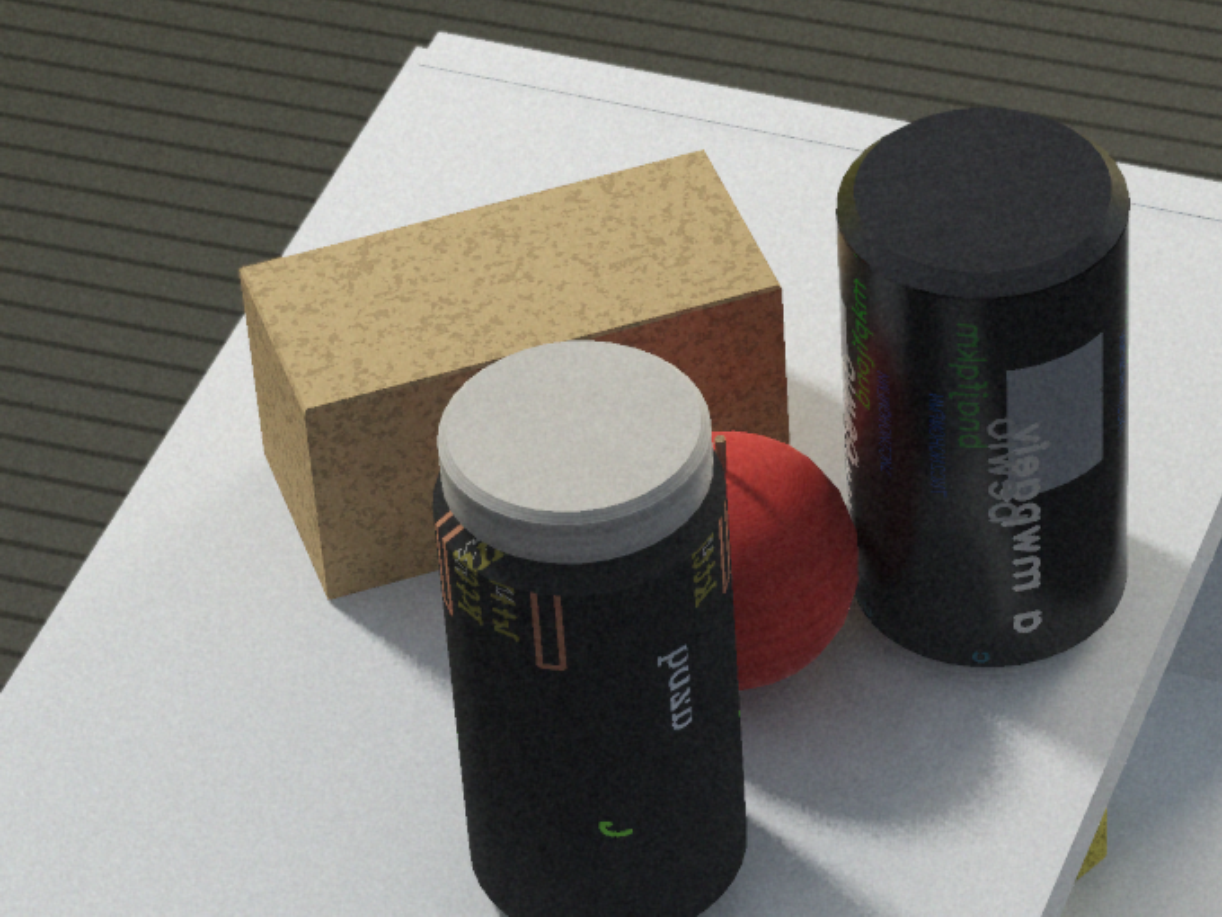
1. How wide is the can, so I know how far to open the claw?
Maybe 65 mm.
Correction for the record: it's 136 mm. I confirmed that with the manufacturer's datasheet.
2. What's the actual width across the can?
136 mm
